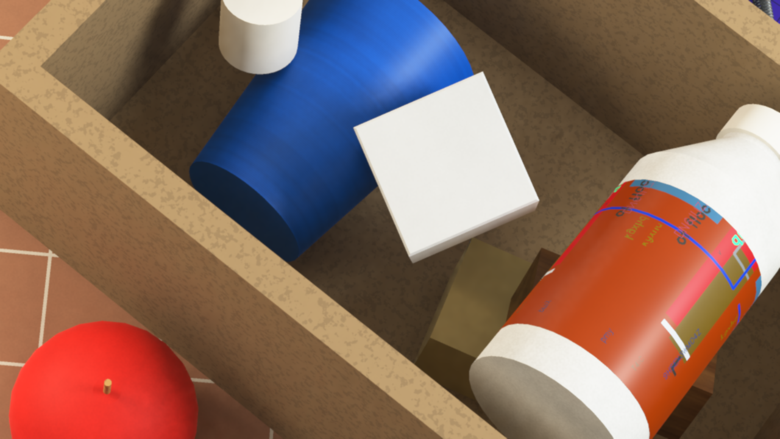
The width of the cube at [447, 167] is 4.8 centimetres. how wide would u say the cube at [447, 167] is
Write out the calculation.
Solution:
True size = 4.8 cm (from the question)
So the width is 4.8 cm.
